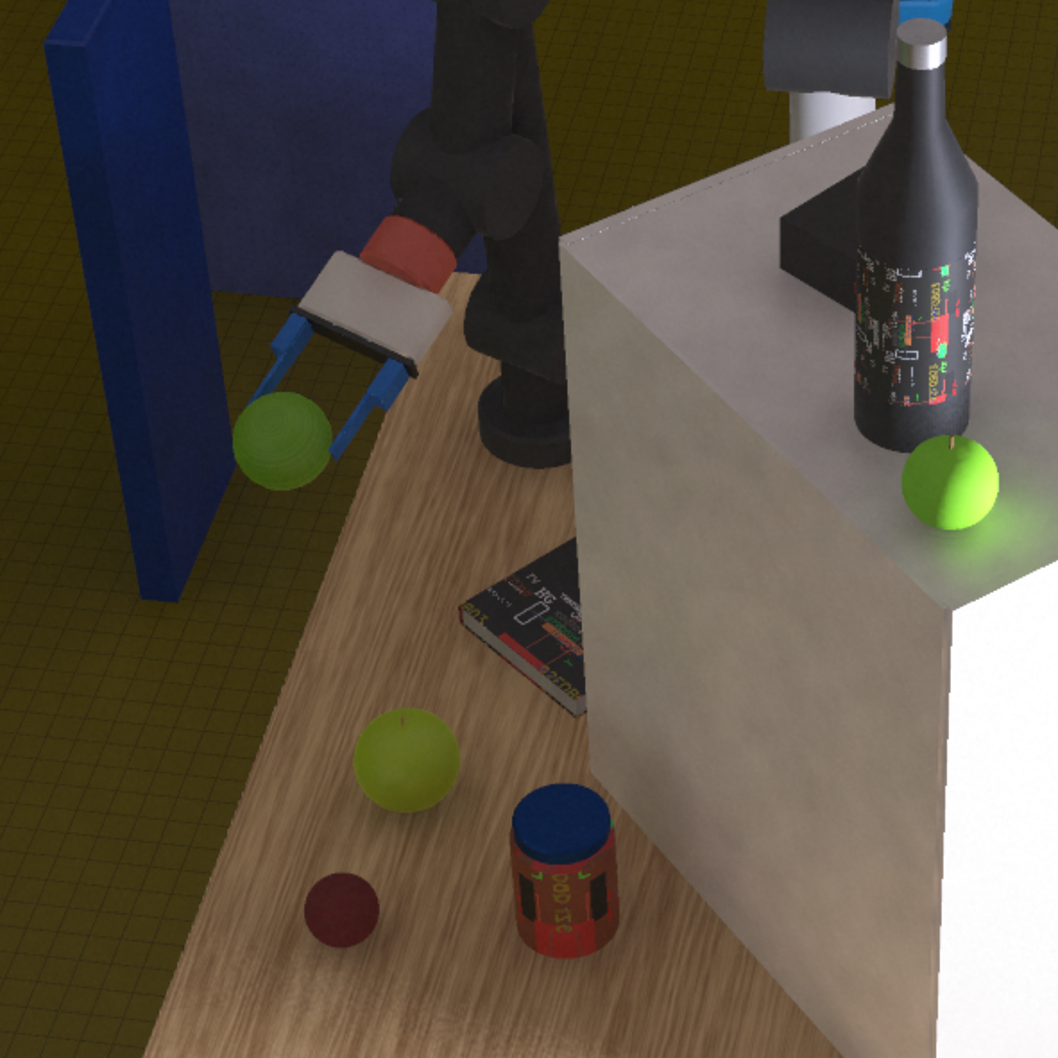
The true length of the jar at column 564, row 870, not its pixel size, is 13 centimetres.
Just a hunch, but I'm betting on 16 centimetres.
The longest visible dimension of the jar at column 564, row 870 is 13 centimetres.
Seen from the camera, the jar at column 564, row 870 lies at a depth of 248 centimetres.
